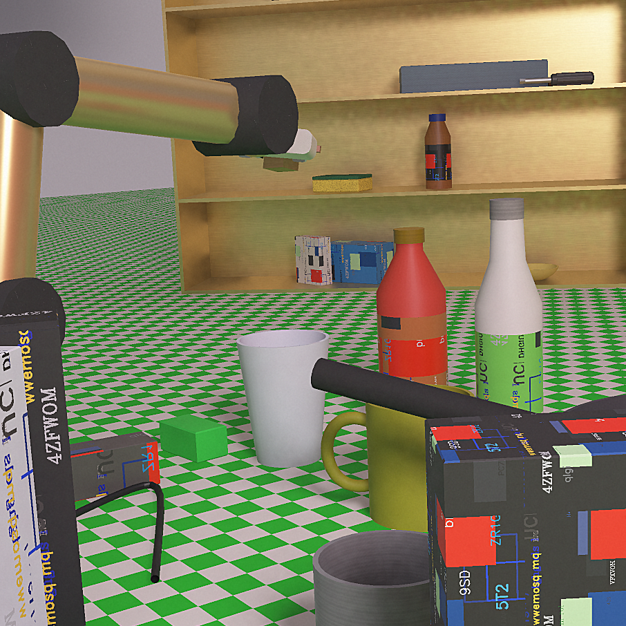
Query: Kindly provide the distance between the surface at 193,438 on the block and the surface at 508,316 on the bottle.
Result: about 30.8 cm
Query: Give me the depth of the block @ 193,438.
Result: about 102.8 cm
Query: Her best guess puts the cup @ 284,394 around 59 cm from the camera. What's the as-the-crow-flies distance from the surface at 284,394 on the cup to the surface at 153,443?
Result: about 12.1 cm
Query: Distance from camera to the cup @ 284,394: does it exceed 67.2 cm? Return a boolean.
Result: true
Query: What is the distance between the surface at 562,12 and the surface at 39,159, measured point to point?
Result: about 127.6 cm
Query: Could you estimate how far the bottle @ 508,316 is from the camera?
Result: about 96.8 cm
